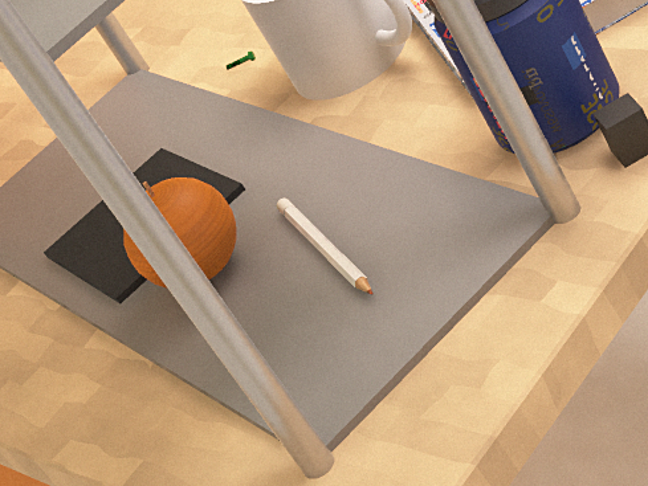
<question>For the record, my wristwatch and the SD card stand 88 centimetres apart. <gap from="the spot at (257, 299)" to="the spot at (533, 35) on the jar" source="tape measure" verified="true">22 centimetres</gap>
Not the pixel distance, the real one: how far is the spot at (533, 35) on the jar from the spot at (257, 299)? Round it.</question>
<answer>22 centimetres.</answer>
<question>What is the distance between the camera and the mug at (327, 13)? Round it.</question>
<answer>105 centimetres.</answer>
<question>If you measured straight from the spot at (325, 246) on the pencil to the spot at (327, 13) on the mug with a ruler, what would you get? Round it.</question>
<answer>19 centimetres.</answer>
